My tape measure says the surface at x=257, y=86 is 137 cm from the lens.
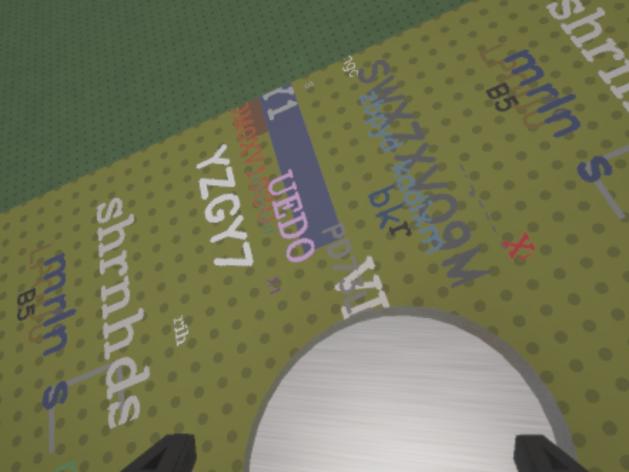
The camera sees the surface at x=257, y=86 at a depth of 137 cm.
